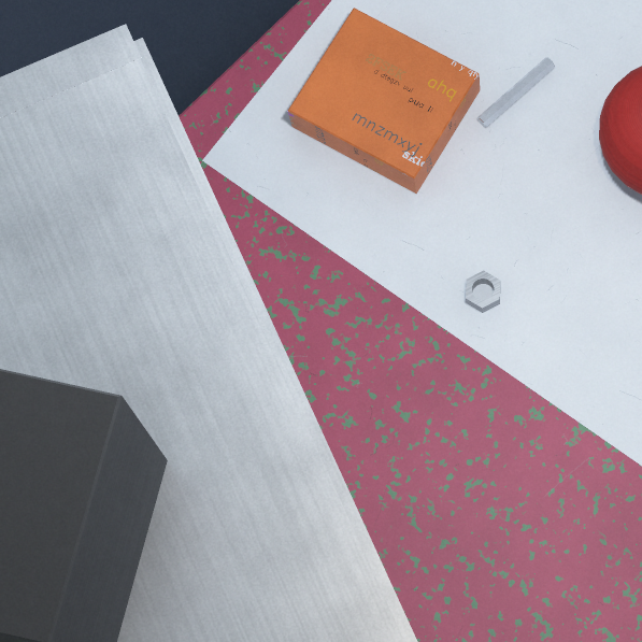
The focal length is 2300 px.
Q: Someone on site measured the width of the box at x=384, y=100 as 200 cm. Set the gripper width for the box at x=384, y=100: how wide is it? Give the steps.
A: 200 cm can't be right, so I'll go by the picture.
Depth ≈ 131.4 cm
Opposite edges: (317, 63), (452, 136)
Apparent span = √((452 - 317)² + (136 - 63)²) = 153 px
True span = depth × apparent span / focal length = 131.4 × 153 / 2300 = 8.7 cm
